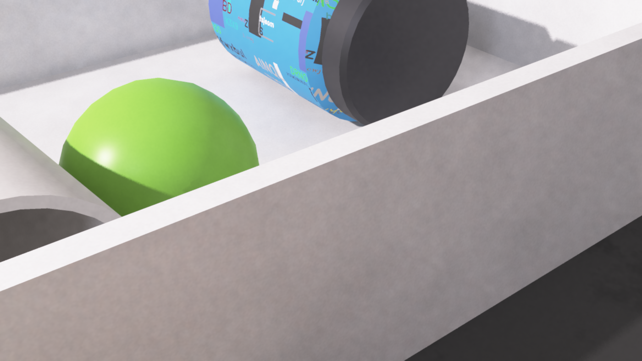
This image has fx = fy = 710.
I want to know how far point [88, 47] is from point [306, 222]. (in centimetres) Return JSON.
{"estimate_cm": 26}

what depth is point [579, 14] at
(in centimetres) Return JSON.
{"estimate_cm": 32.9}

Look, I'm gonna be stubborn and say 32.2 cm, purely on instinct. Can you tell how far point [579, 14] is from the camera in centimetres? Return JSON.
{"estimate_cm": 32.9}

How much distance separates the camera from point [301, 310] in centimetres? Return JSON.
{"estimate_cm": 16.3}

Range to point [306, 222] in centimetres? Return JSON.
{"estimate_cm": 15.1}

